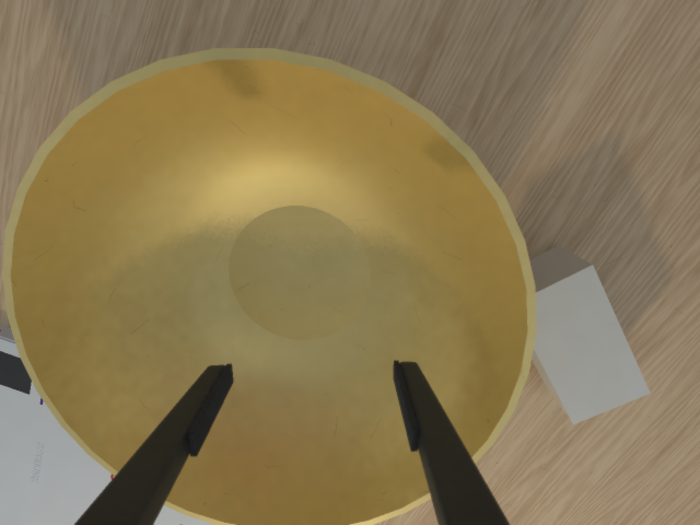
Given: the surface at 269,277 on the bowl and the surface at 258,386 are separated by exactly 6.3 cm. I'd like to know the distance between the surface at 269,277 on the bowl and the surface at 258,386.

6.3 cm

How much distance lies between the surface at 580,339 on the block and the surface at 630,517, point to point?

17.2 cm

